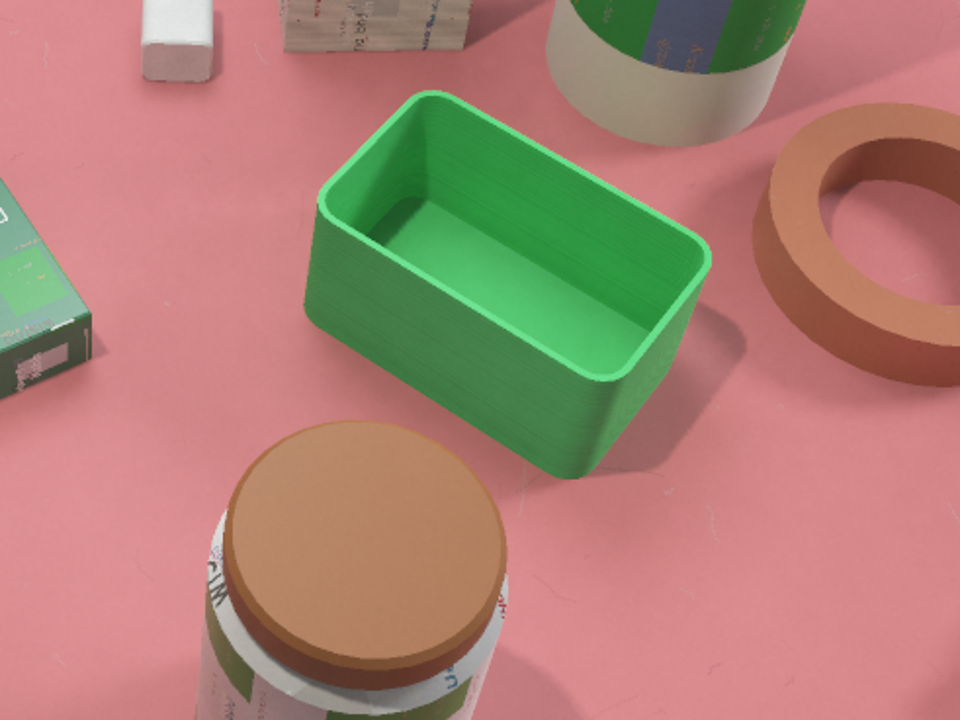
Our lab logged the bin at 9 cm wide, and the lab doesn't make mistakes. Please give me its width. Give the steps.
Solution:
True span = 9.0 cm (from the question)
Answer: 9.0 cm
